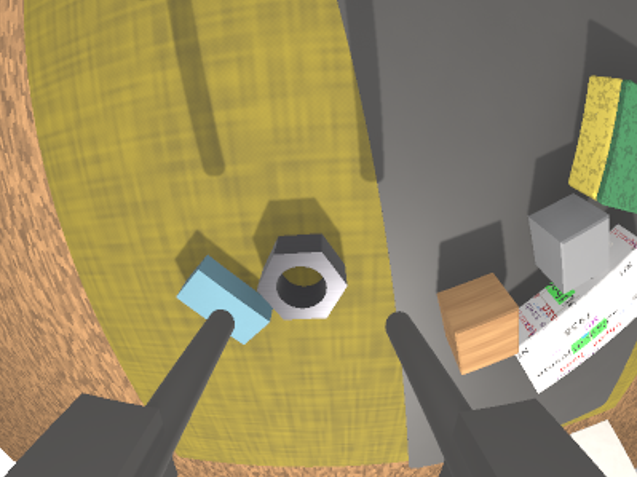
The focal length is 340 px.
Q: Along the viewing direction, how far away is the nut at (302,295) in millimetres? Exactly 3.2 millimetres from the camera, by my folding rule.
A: About 178 millimetres, going by the photo. Is 3.2 millimetres a typo?
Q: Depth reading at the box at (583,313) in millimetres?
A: approximately 163 millimetres
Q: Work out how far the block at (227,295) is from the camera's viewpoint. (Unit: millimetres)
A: approximately 170 millimetres
